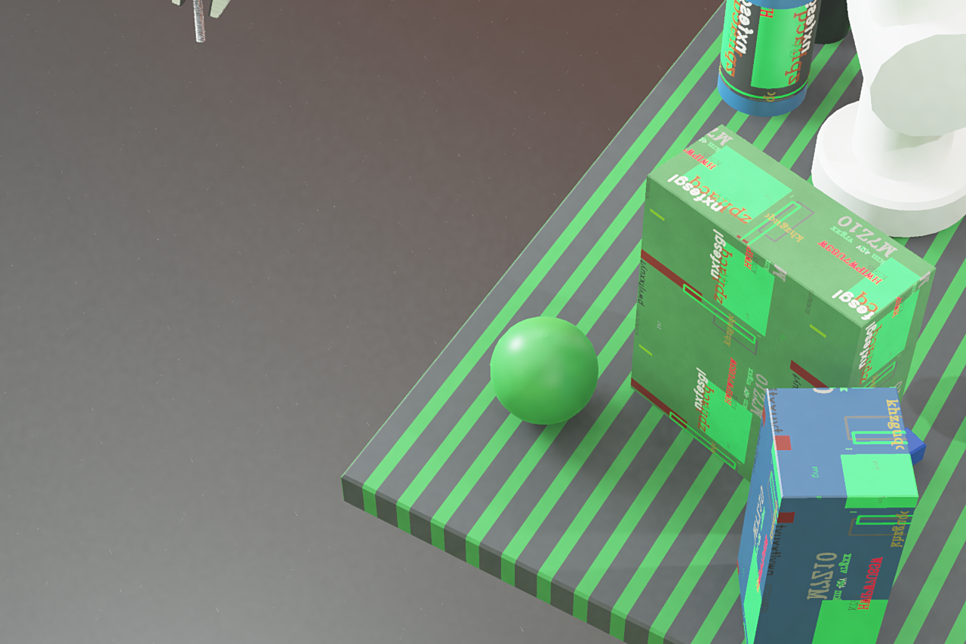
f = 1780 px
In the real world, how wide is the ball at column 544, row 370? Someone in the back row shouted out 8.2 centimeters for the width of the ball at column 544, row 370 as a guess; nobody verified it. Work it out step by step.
Depth ≈ 113.5 cm
Endpoints: (490, 370), (598, 370)
Span in the image = 598 − 490 = 108 px
Real span = depth × span in the image ÷ focal length = 113.5 × 108 ÷ 1780 = 6.9 cm
